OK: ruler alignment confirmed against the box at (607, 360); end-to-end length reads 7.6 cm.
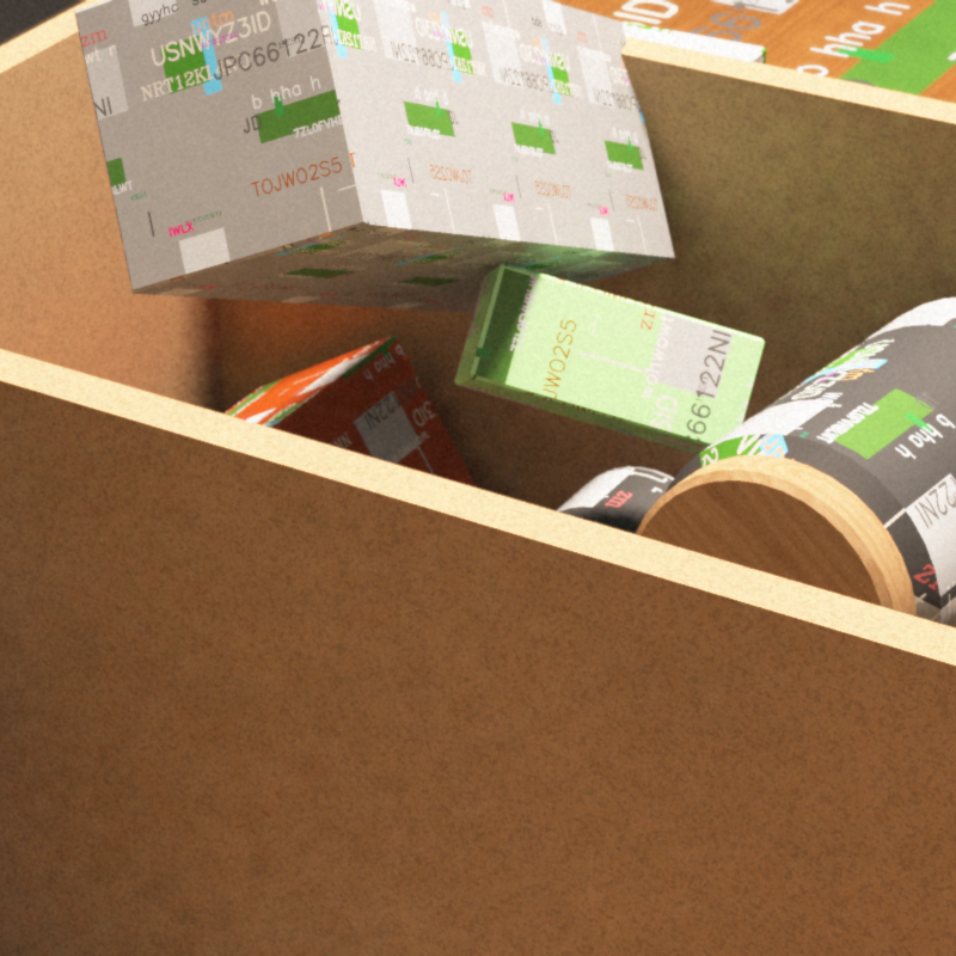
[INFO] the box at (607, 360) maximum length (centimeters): 7.6
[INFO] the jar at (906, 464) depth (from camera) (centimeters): 75.9
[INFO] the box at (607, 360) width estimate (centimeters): 3.4
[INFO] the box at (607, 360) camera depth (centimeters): 81.5
